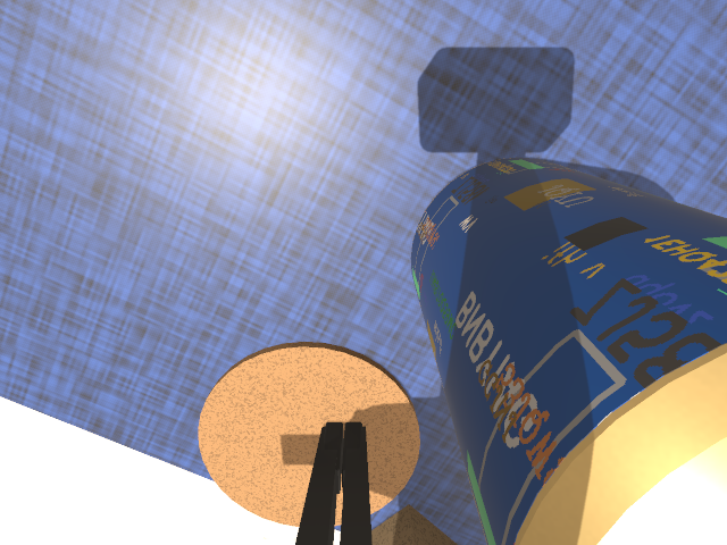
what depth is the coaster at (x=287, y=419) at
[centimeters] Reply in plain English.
Estimated at 18.1 centimeters.
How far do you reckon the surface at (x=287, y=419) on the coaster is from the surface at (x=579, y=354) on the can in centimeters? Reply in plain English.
Close to 14.7 centimeters.
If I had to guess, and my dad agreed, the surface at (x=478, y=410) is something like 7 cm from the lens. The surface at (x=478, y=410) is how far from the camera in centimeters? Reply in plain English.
It's about 6.8 centimeters away.
